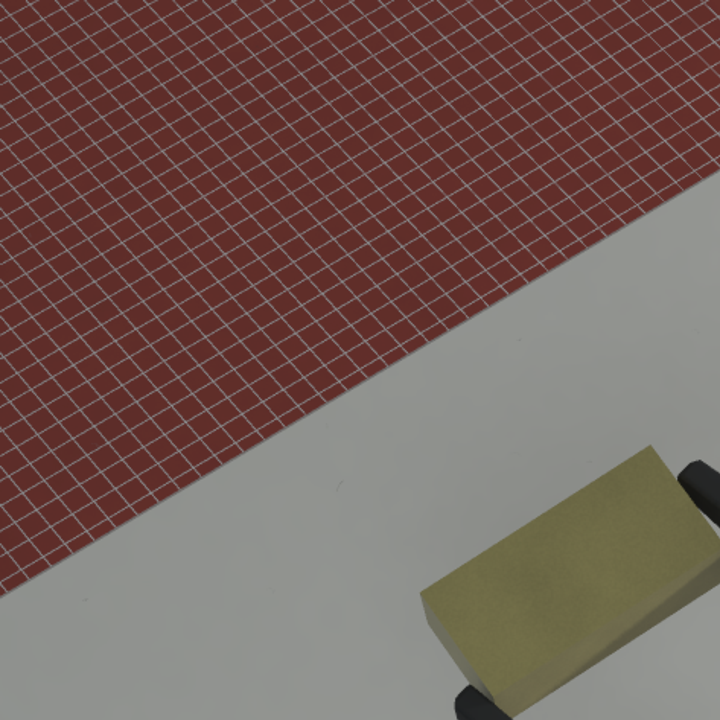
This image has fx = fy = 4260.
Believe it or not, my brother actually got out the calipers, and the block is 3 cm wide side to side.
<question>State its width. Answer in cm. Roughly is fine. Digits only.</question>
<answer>3</answer>
